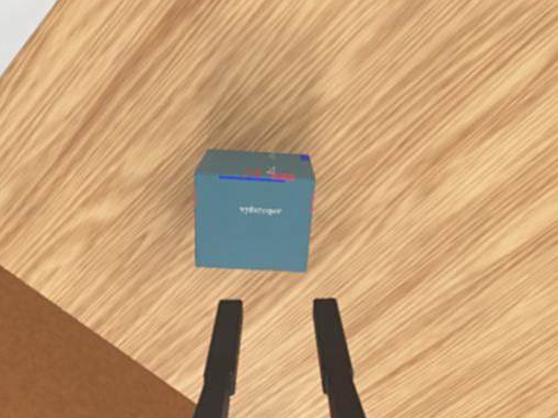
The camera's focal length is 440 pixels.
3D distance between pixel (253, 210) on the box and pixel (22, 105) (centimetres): 15
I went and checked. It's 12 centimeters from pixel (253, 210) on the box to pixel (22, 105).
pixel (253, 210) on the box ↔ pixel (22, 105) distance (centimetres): 12
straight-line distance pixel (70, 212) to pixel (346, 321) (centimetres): 16
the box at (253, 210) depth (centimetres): 18
